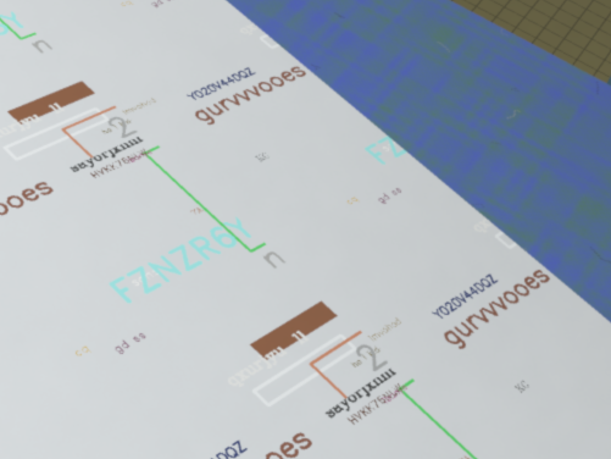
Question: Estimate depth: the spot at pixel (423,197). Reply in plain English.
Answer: Roughly 36.4 centimeters from the viewpoint.

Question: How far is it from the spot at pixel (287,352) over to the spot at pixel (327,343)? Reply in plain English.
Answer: That's roughly 1 centimeter.

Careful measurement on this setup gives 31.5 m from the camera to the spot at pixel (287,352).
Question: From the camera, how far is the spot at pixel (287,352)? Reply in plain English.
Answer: That 31.5 m doesn't fit this picture. I'd estimate 31.5 centimeters.

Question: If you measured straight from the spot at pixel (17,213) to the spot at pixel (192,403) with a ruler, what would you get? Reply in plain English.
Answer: About 6.4 centimeters, straight-line.

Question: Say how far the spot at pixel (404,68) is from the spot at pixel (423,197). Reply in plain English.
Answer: Around 5.2 centimeters, point to point.

